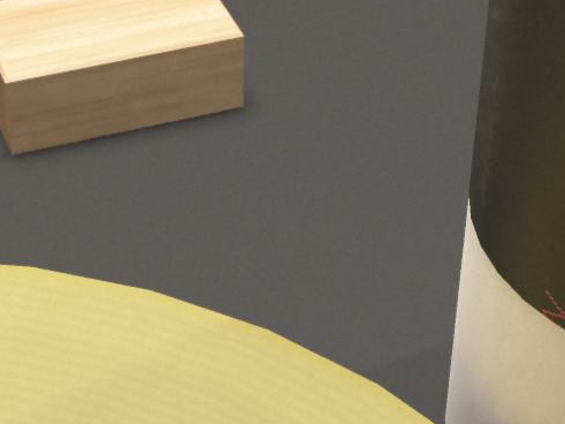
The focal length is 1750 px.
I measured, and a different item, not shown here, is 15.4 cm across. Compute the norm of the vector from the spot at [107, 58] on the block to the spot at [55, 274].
I get 5.7 cm.

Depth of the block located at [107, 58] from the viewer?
The block located at [107, 58] sits about 28.4 cm away.

